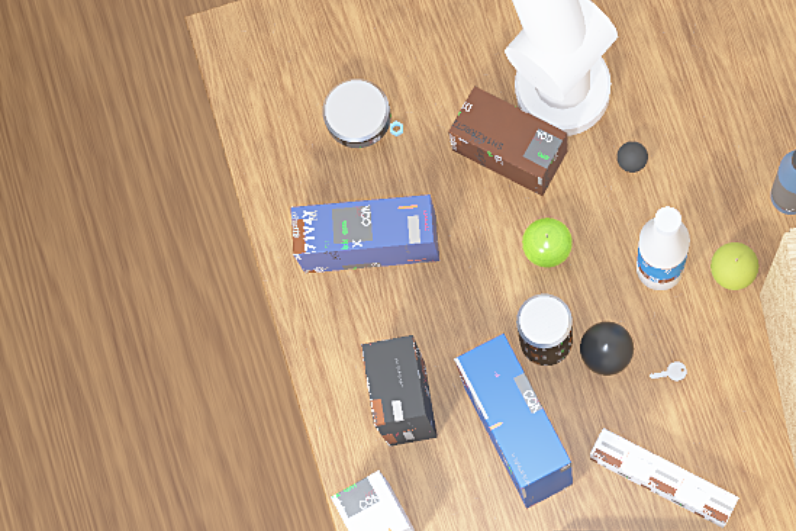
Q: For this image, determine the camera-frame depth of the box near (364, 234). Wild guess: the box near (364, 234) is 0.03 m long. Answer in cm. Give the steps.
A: Real size: about 17.2 cm
Opposite edges: (293, 240), (435, 227)
Size in the image = sqrt((435 - 293)^2 + (240 - 227)^2) = 143 px
Focal length: about 1890 px
Distance = focal length * real size / size in the image = 1890 * 17.2 / 143 = 227.3 cm
